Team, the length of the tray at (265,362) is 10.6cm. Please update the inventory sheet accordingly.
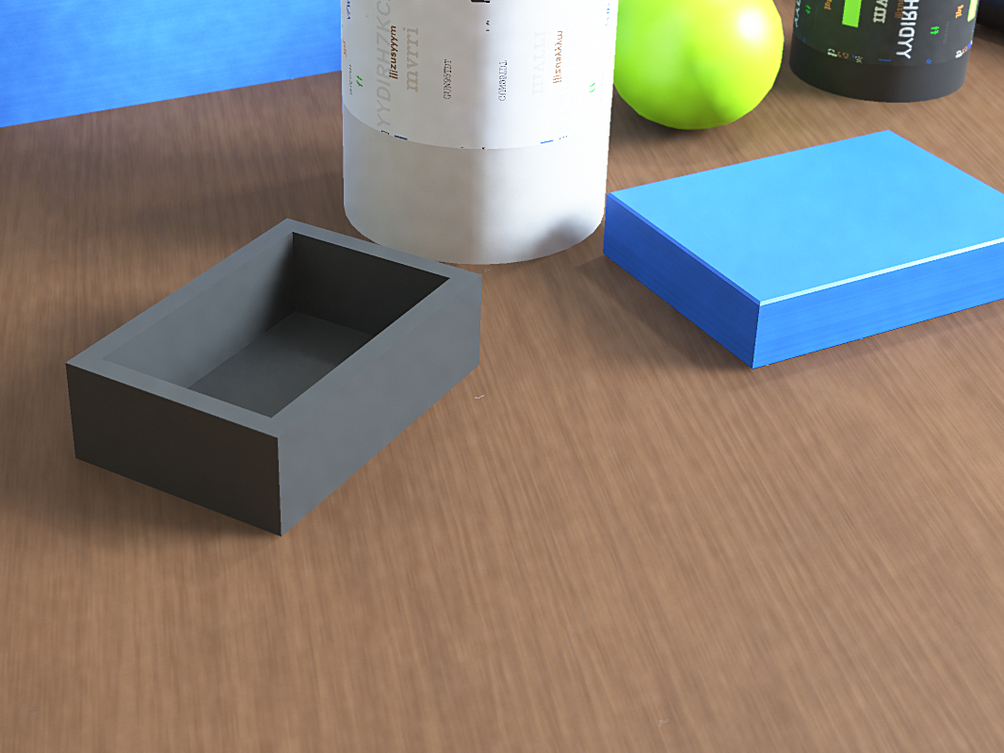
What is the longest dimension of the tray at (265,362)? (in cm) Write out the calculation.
Physical size = 10.6 cm, as given
No estimate is needed, so the answer is 10.6 cm.
